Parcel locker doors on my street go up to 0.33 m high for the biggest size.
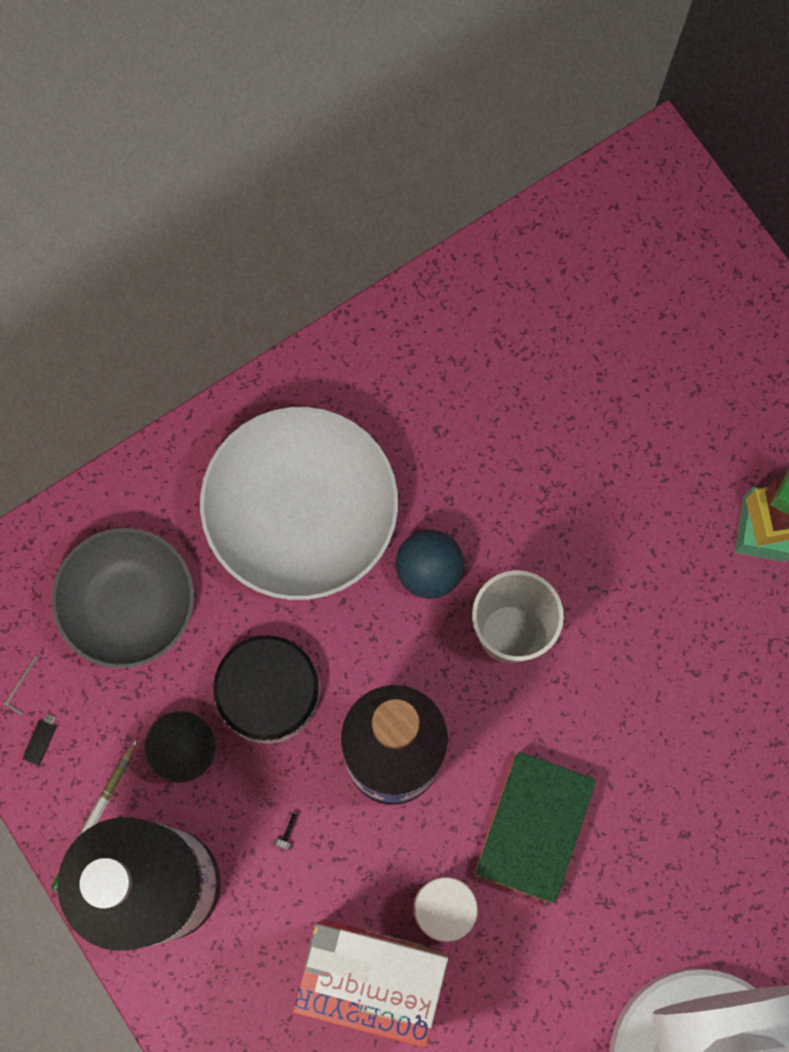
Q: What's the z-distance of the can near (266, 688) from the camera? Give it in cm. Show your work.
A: Real size ≈ 8.4 cm
Opposite edges: (229, 726), (304, 651)
Apparent size = √((304 - 229)² + (726 - 651)²) = 106 px
Focal length ≈ 1710 px
Depth = focal length · real size / apparent size = 1710 · 8.4 / 106 = 135.5 cm
